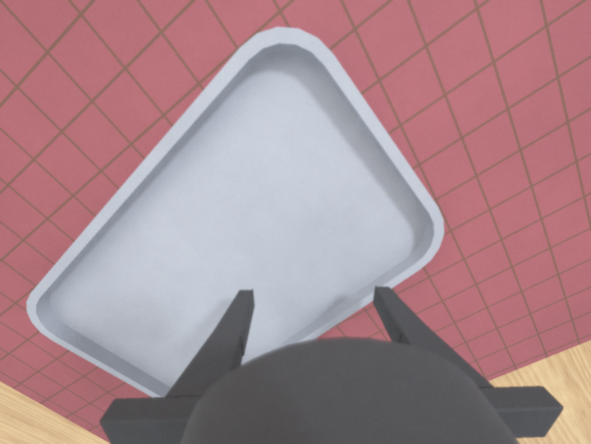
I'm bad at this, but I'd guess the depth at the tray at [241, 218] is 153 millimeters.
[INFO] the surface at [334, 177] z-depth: 107 millimeters.
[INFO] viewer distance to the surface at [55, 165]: 106 millimeters.
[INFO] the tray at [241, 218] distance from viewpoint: 114 millimeters.
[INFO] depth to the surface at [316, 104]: 96 millimeters.
